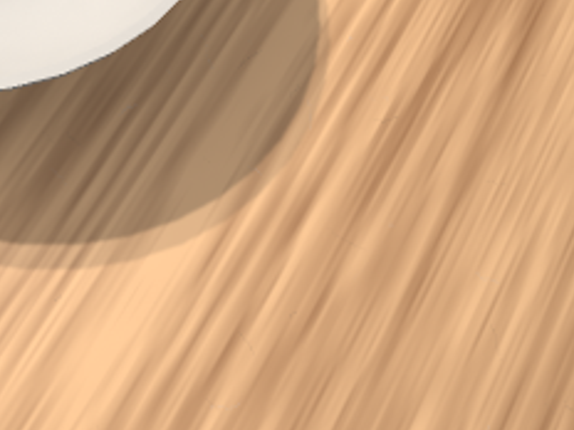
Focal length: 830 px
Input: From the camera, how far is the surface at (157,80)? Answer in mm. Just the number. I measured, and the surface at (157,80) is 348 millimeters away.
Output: 348
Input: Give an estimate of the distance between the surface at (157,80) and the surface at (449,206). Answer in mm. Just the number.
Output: 129
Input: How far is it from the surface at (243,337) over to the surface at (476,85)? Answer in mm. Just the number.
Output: 152
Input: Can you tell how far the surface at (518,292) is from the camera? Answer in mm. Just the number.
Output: 336
